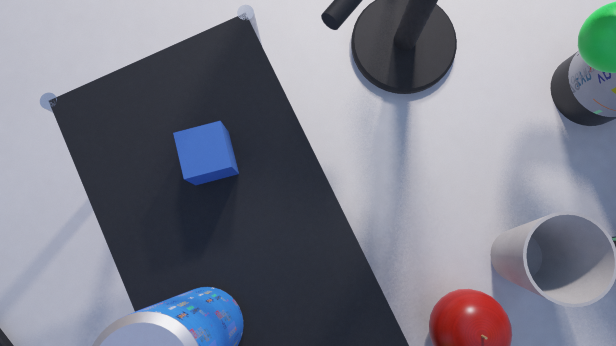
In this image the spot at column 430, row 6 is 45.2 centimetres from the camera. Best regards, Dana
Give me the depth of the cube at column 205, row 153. 32.3 centimetres
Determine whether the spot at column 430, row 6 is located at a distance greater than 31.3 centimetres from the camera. Yes
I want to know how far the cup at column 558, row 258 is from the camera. 50 centimetres
